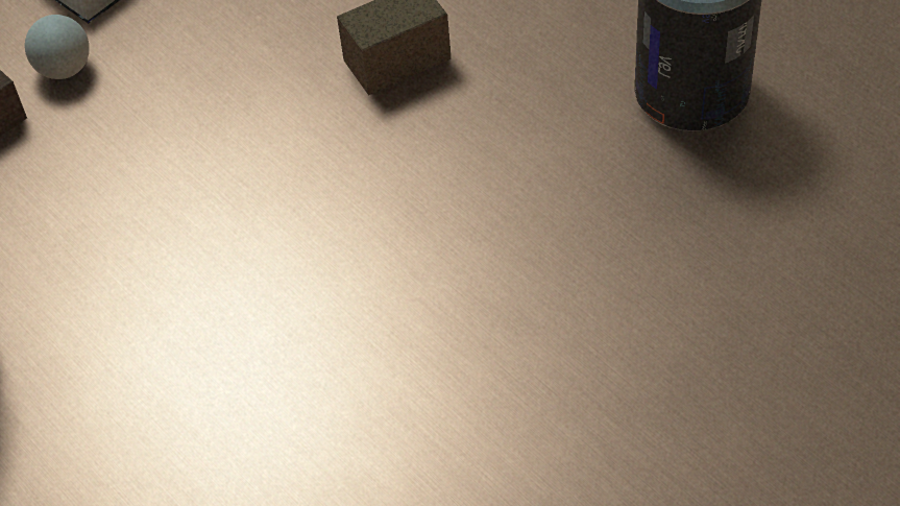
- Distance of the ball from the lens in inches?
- about 44.3 inches
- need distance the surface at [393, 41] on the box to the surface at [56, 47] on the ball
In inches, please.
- about 8.9 inches
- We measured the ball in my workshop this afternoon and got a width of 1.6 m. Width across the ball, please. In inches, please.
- About 1.6 inches, going by the photo. Is 1.6 m a typo?
